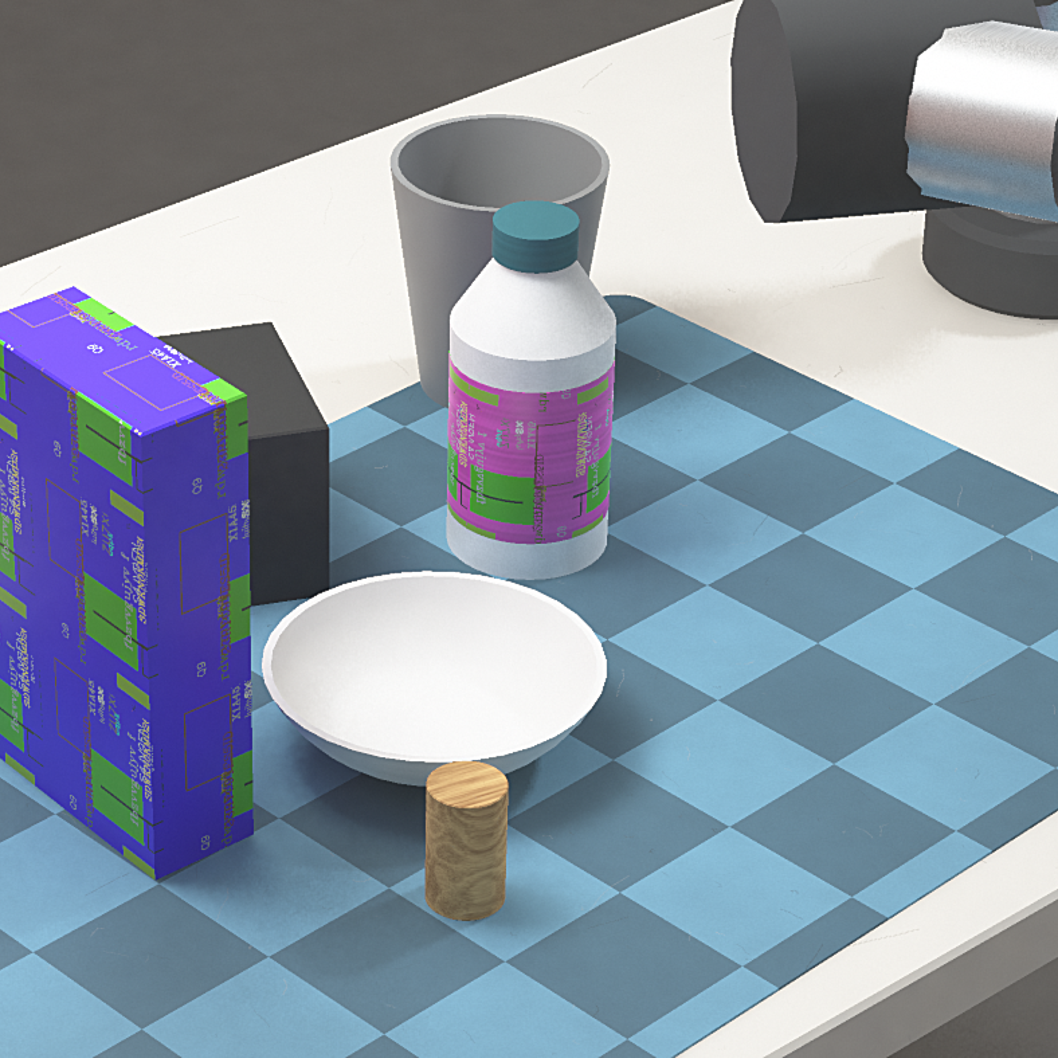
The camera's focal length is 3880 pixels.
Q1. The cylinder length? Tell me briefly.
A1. Looks like 5 centimeters.

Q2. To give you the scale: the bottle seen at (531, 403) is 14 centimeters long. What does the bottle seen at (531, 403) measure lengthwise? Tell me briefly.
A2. 14 centimeters end to end.

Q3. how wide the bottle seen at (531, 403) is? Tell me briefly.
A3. 5.9 centimeters wide.

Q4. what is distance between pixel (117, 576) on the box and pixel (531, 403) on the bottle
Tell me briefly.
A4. 22.4 centimeters

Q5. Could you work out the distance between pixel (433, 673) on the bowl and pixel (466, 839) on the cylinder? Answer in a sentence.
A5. It comes to 13.9 centimeters.

